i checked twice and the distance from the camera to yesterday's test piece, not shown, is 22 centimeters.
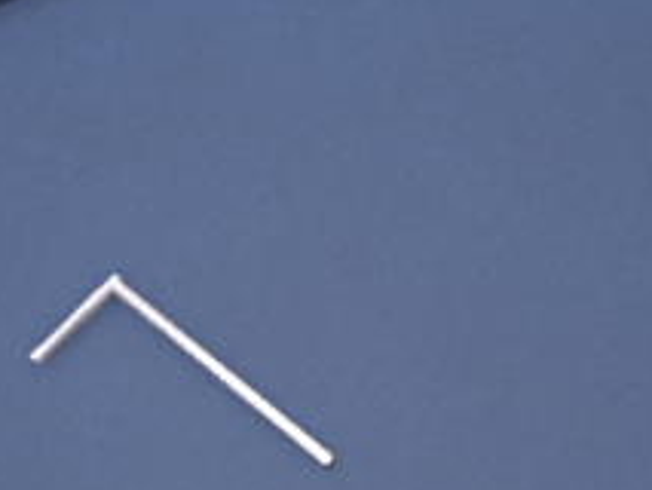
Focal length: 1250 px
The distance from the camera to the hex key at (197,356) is 25.6 centimeters.
